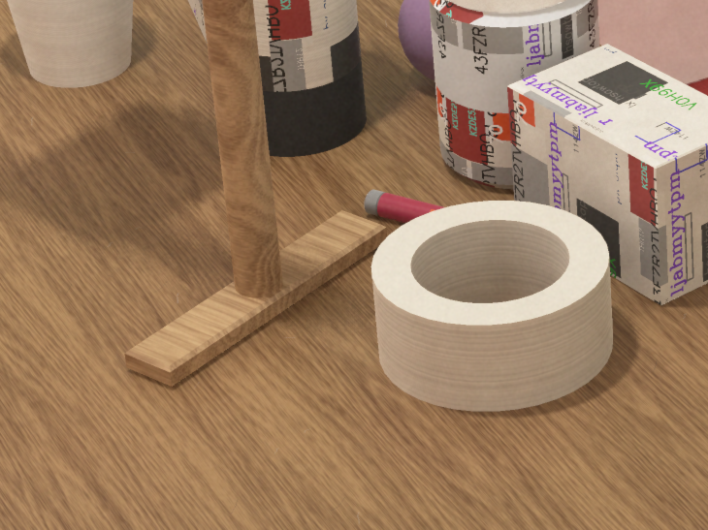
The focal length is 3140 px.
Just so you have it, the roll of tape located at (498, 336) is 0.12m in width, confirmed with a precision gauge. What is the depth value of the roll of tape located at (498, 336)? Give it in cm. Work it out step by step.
True size ≈ 12.0 cm (from the question)
Edge pixels: (375, 316), (610, 295)
Size in the image = √((610 − 375)² + (316 − 295)²) = 236 px
Depth = focal length × true size / size in the image = 3140 × 12.0 / 236 = 159.7 cm
